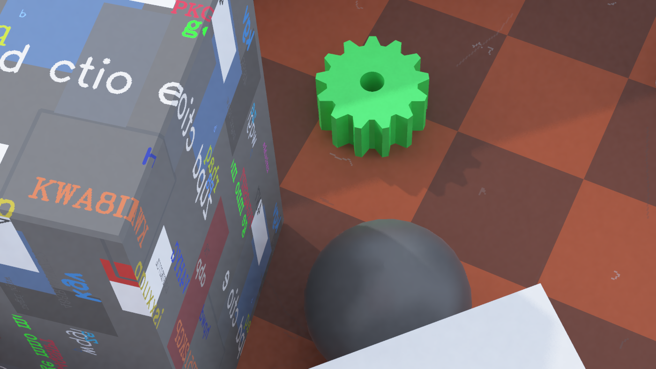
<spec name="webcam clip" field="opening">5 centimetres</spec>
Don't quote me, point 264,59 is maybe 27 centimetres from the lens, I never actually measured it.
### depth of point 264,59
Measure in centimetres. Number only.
34.3

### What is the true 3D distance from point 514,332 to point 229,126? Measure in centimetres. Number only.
7

